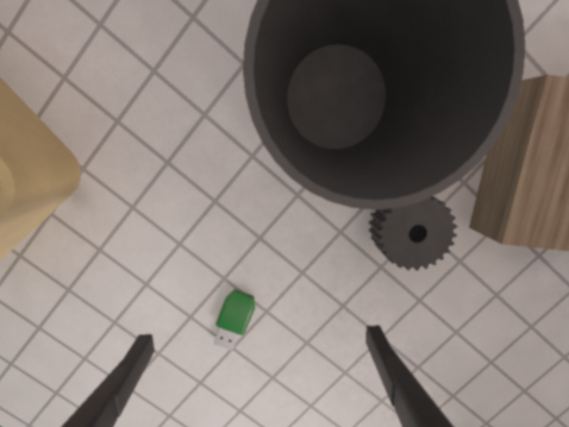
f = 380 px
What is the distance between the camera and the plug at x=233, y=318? 218 mm
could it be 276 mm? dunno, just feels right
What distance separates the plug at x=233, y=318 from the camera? 218 mm
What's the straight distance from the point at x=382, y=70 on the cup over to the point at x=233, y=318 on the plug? 154 mm
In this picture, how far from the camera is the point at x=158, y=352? 230 mm
